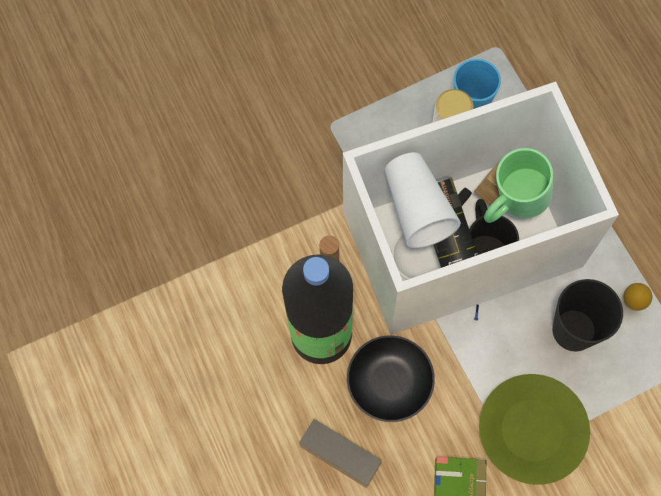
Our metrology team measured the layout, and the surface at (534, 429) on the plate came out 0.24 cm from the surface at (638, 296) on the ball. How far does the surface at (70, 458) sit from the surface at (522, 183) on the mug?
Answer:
0.73 metres.
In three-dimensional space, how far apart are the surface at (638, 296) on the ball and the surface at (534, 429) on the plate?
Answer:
About 0.24 metres, going by the photo. Is 0.24 cm a typo?
